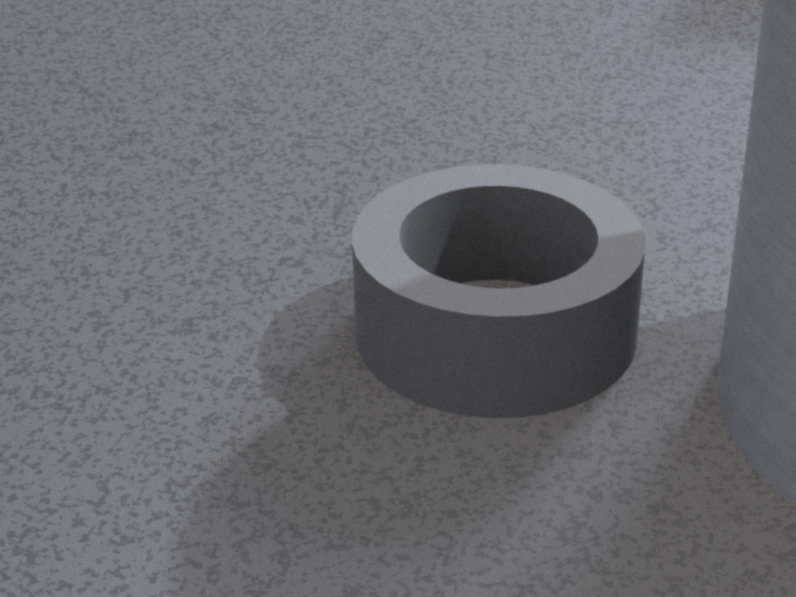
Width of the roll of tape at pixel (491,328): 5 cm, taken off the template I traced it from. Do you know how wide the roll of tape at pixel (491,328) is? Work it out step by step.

Real span = 5.0 cm (your figure)
No estimate is needed, so the answer is 5.0 cm.
